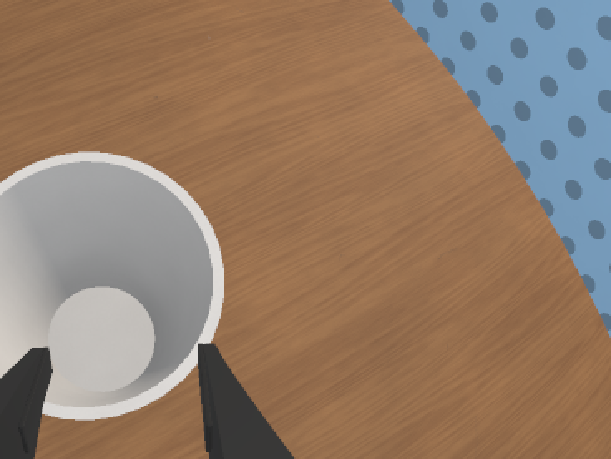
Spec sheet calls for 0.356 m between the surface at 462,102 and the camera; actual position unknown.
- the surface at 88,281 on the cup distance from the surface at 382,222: 0.144 m
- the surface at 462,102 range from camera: 0.32 m
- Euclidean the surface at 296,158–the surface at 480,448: 0.169 m
